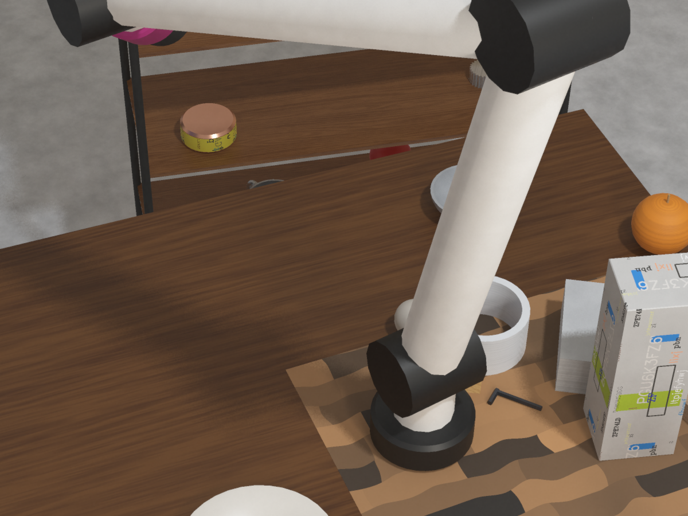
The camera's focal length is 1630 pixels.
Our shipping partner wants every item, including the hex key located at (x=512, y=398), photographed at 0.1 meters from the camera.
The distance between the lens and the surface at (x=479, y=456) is 1.5 meters.
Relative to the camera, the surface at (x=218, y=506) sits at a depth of 1.4 meters.
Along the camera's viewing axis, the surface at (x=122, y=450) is 1.5 meters out.
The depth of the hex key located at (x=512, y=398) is 1.6 meters.
